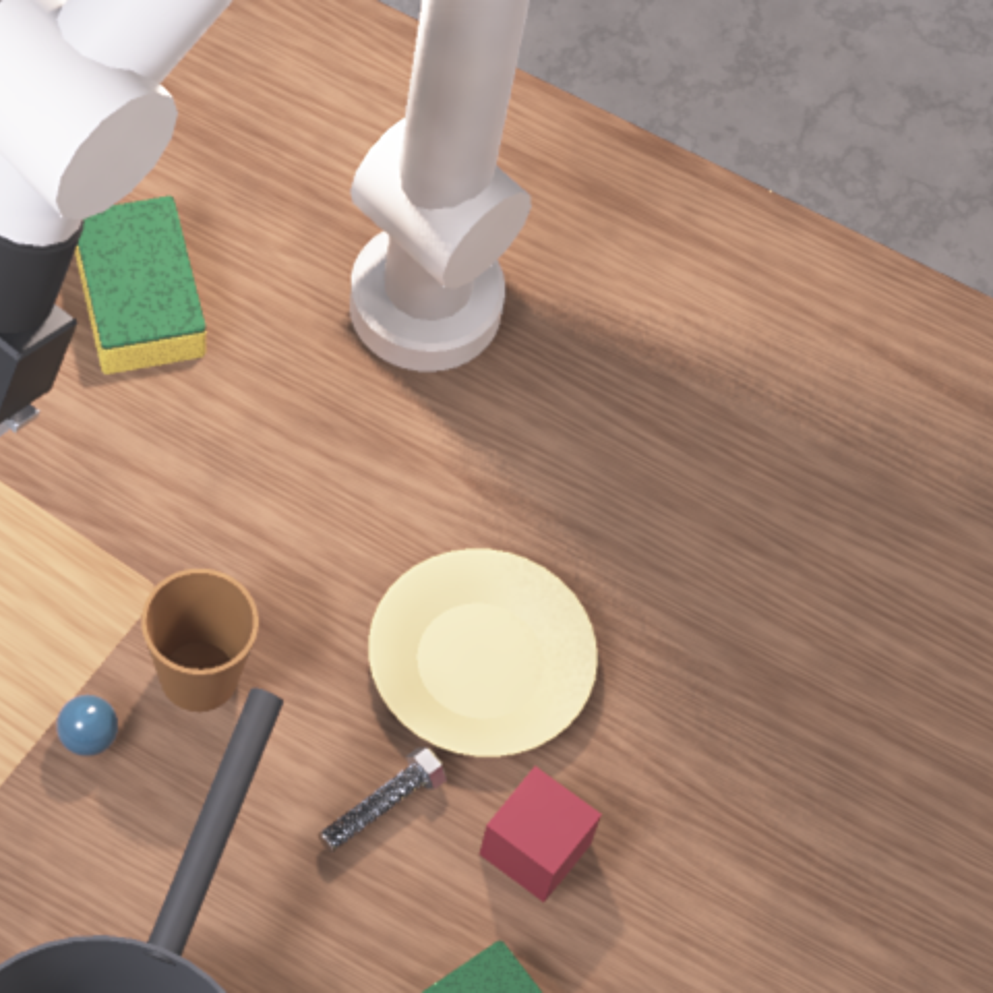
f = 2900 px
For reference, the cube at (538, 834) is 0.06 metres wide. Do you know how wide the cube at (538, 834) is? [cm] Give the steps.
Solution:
Physical size ≈ 6.0 cm (given)
There's nothing to calculate: the width is 6.0 cm.
